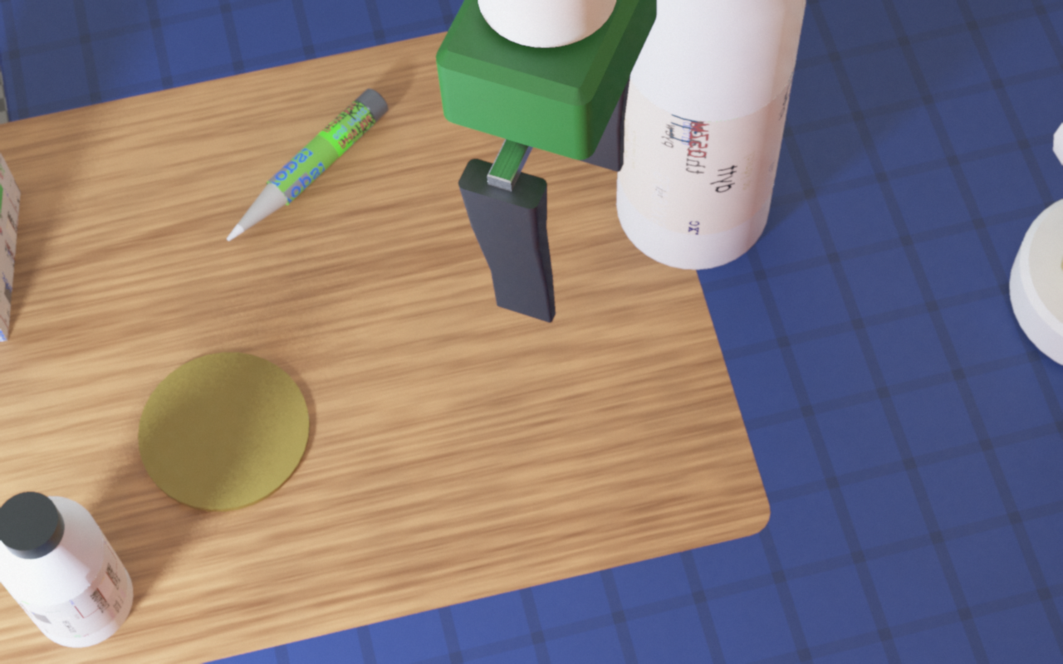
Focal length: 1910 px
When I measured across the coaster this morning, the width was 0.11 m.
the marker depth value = 1.31 m.
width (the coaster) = 0.11 m.
